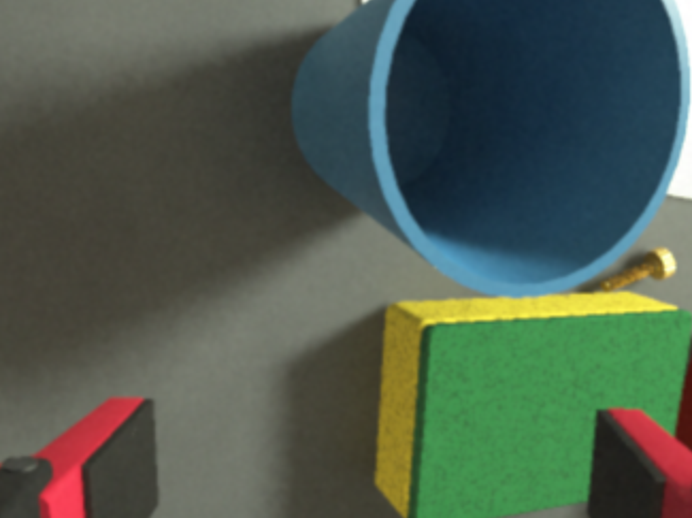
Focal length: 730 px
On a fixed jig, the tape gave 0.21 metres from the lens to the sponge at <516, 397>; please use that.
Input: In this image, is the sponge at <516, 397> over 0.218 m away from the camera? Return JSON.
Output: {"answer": false}
